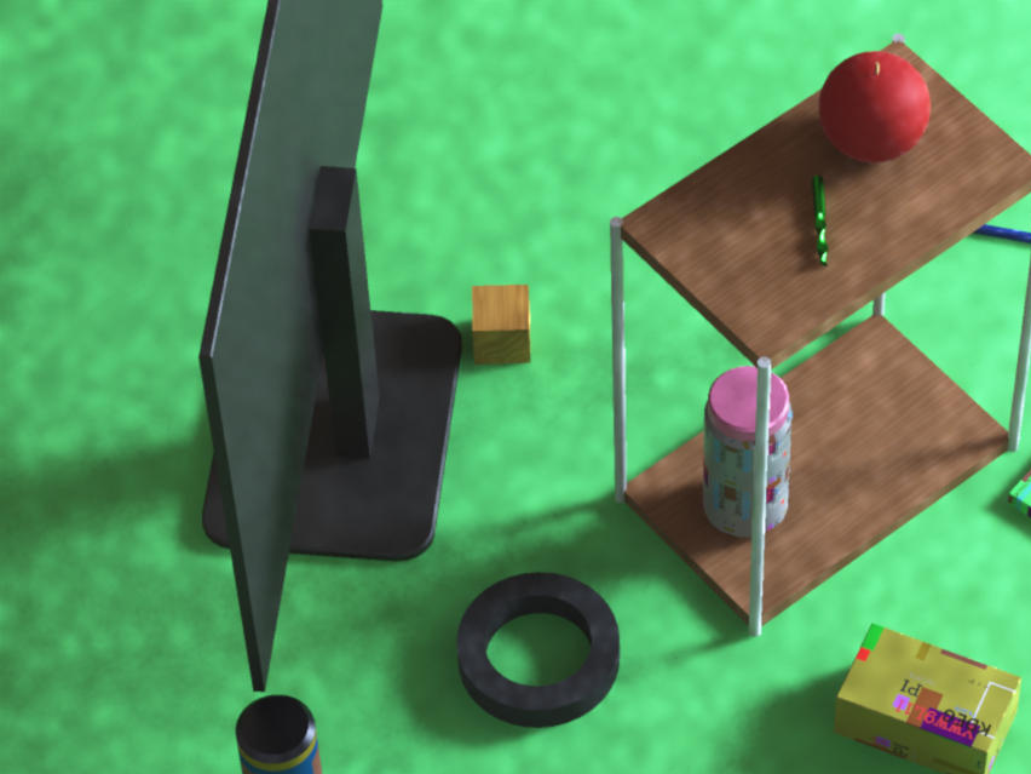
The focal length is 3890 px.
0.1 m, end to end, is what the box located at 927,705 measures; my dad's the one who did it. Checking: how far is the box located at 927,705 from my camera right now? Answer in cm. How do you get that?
Real size ≈ 10.0 cm (given)
Edge pixels: (847, 675), (1006, 734)
Size in the image = √((1006 − 847)² + (734 − 675)²) = 170 px
Depth = focal length × real size ÷ size in the image = 3890 × 10.0 ÷ 170 = 228.8 cm
